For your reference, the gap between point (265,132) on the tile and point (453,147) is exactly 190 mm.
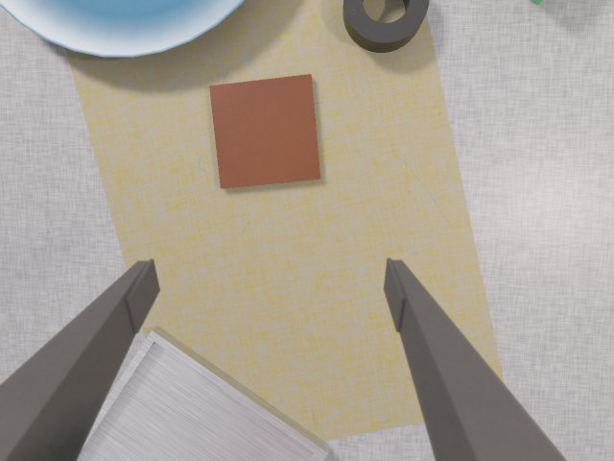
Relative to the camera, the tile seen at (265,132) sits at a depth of 401 mm.
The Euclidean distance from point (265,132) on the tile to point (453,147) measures 190 mm.
